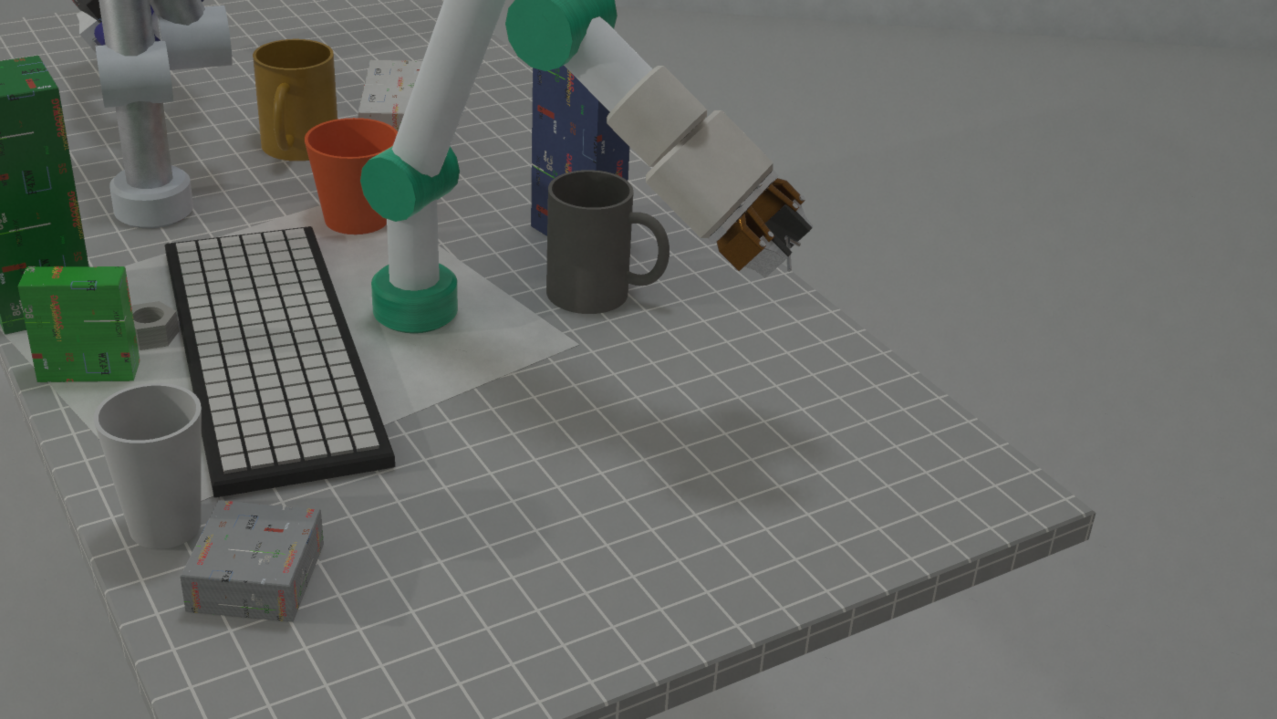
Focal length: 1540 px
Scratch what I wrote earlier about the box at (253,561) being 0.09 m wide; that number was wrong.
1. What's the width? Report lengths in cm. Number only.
7.9
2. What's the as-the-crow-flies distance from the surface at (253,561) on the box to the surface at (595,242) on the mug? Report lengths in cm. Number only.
42.8
